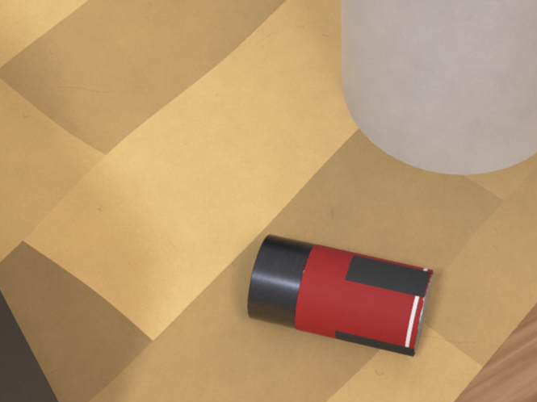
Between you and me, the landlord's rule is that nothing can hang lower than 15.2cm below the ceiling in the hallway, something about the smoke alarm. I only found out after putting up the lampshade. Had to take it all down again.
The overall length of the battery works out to 5.1cm.
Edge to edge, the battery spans 2.5cm.
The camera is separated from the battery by 33.3cm.
